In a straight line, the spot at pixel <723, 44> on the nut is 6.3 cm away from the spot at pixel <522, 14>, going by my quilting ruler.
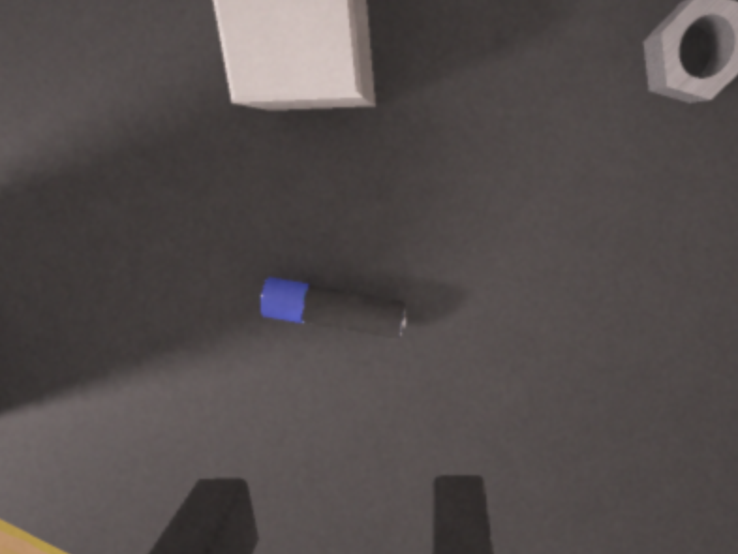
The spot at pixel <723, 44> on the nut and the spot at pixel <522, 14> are 6.3 cm apart.
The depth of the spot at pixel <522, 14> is 15.9 cm.
